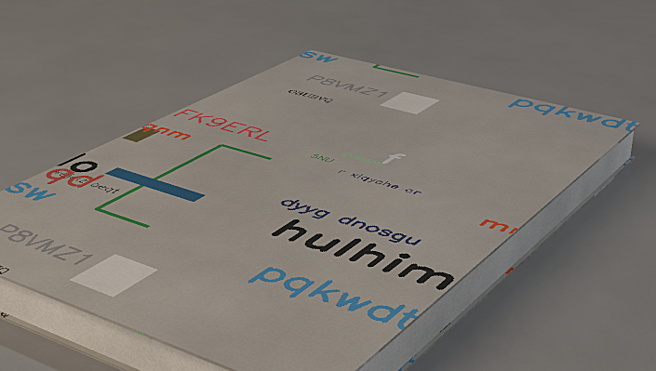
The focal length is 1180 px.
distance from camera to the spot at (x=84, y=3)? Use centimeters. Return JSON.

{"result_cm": 68.3}

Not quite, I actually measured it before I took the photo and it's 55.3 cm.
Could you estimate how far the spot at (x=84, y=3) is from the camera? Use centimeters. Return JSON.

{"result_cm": 55.3}

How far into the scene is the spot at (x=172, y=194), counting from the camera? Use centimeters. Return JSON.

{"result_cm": 33.3}

